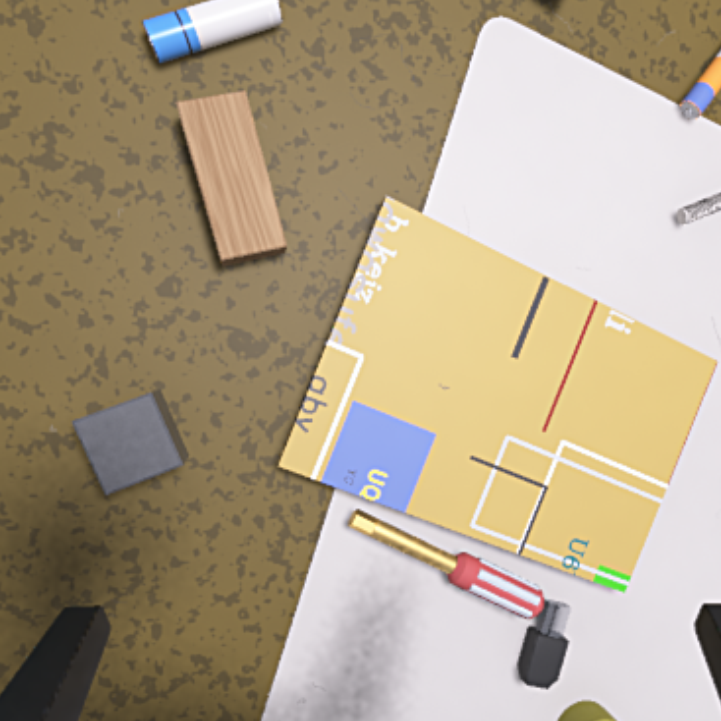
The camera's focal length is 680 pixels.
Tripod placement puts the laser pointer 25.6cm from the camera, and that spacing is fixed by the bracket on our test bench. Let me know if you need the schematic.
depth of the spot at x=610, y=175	31.5cm.
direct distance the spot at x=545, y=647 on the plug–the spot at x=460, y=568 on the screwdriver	5.9cm.
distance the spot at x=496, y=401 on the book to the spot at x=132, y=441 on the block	14.9cm.
